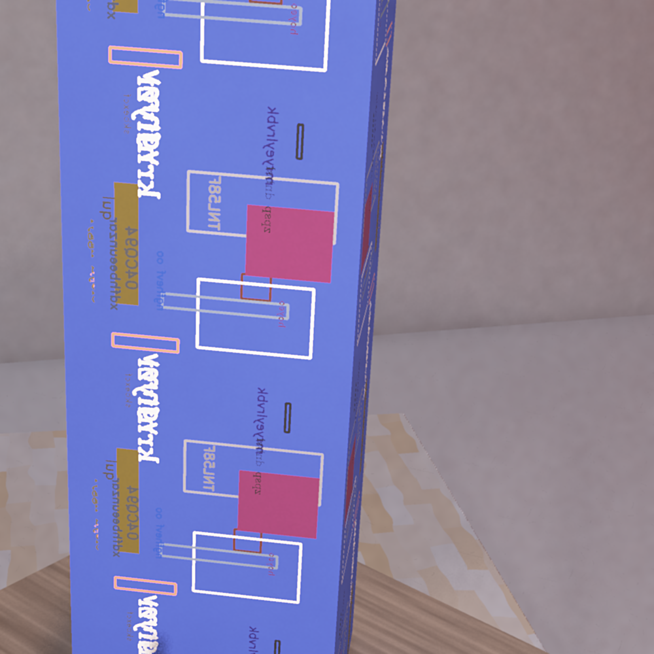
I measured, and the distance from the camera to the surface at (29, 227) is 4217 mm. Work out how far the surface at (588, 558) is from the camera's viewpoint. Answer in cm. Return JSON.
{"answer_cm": 344.7}
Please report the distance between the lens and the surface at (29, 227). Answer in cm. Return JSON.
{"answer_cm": 421.7}
